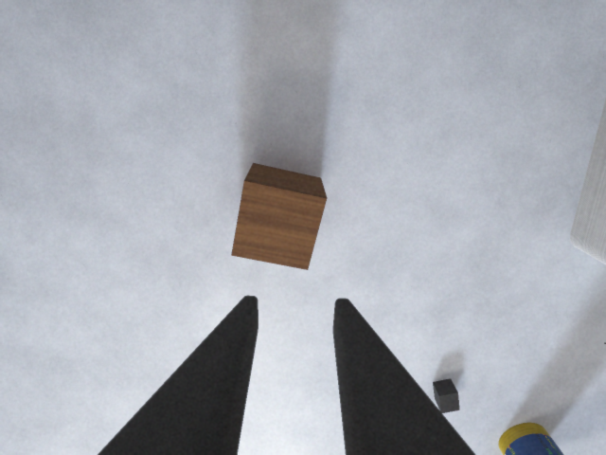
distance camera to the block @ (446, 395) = 39.1 centimetres.
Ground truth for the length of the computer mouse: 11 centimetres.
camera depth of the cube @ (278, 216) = 26.4 centimetres.
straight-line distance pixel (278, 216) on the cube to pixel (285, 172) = 5.7 centimetres.
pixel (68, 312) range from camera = 36.3 centimetres.
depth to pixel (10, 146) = 30 centimetres.
